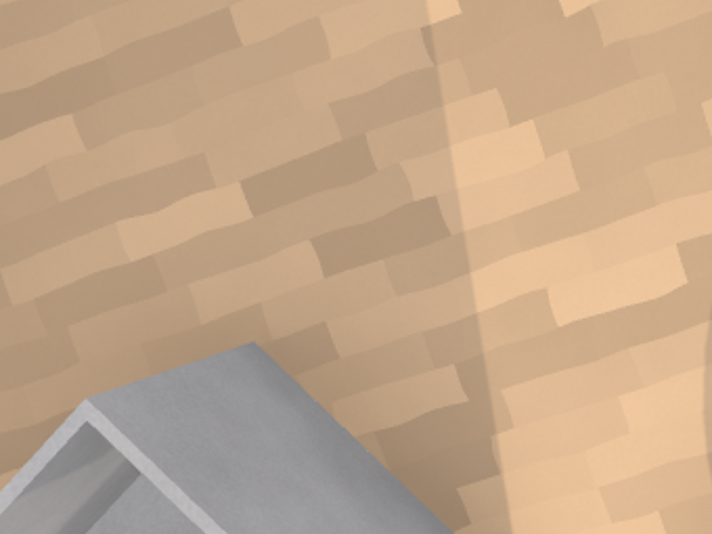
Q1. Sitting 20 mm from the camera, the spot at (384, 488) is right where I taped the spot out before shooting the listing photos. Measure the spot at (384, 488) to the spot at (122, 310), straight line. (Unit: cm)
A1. 7.7 centimetres

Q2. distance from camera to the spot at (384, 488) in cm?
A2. 20 mm can't be right. It looks like about 20.1 centimetres.

